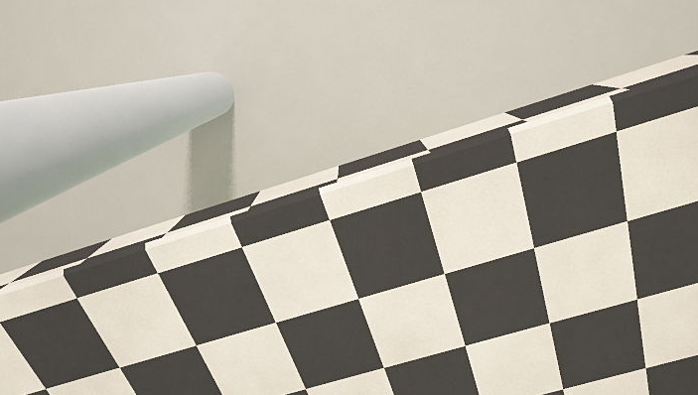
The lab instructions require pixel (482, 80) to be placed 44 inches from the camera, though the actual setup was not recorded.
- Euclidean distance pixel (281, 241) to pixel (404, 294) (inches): 2
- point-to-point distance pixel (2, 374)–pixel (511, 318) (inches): 9
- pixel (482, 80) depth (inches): 37
